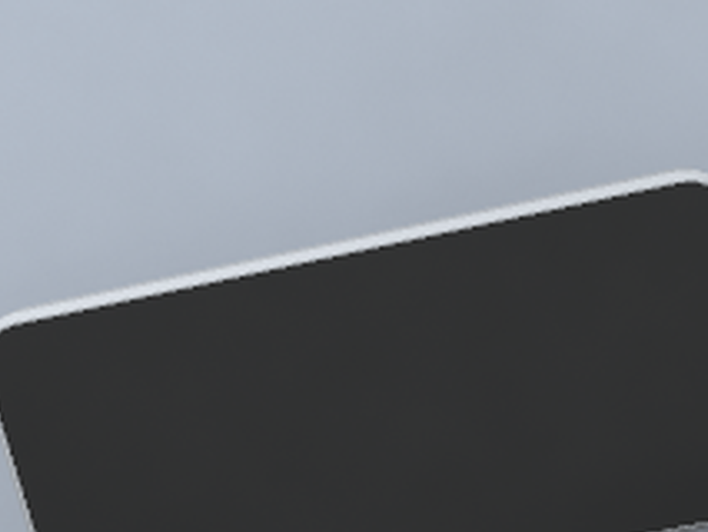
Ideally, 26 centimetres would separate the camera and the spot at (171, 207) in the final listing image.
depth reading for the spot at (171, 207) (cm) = 24.3
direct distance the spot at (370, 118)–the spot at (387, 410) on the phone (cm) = 5.8
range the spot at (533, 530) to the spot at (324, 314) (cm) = 6.2
